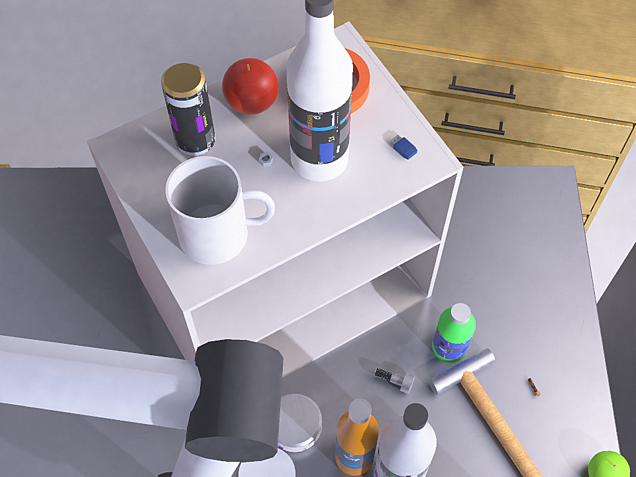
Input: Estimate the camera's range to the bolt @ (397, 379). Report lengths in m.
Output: 1.473
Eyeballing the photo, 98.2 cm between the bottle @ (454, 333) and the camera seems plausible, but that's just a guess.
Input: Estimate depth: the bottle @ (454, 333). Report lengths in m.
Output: 1.42
